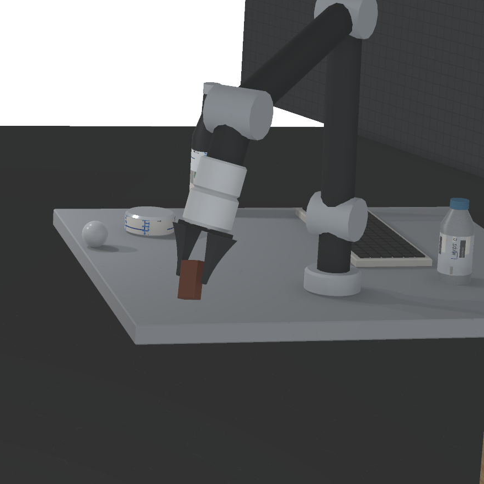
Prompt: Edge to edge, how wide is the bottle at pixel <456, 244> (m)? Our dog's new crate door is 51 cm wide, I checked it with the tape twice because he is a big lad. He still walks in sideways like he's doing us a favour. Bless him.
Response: 0.05m.

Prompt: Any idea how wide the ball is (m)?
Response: 0.04m.

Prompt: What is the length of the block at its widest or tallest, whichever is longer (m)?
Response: 0.05m.

